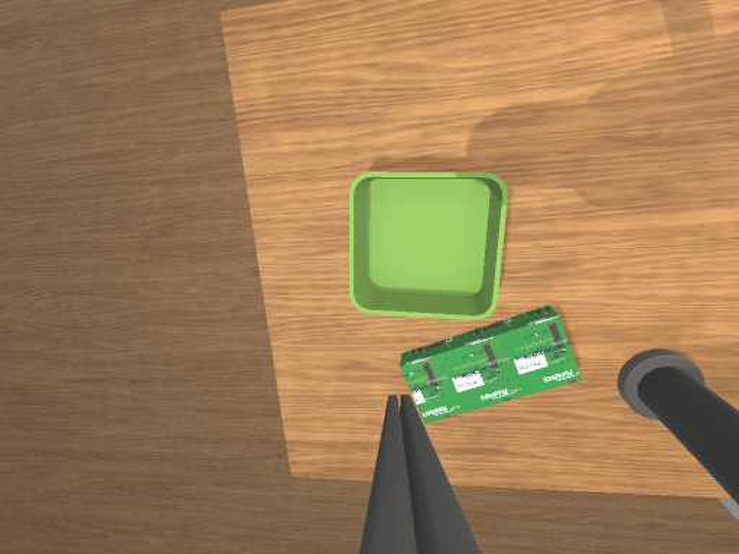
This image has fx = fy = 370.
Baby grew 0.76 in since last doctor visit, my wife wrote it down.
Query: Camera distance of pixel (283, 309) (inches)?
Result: I'd say 20.8 in.
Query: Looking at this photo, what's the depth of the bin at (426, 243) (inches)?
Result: The camera is 18.6 in from the bin at (426, 243).
